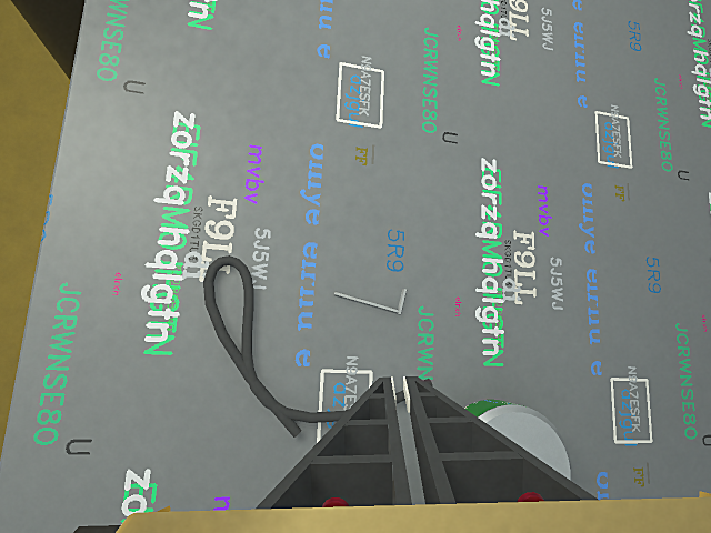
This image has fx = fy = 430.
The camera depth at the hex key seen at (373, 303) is 298 millimetres.
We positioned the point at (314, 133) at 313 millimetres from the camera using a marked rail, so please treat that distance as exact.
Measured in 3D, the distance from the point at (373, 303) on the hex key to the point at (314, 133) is 131 millimetres.
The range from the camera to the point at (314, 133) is 313 millimetres.
